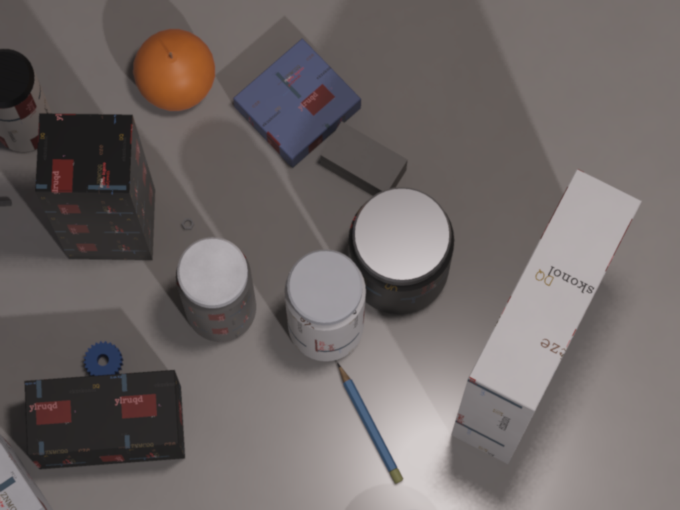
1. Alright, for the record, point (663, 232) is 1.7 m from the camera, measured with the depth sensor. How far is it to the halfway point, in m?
0.85
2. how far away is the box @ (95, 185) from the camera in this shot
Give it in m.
1.51
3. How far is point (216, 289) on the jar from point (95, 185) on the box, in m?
0.12
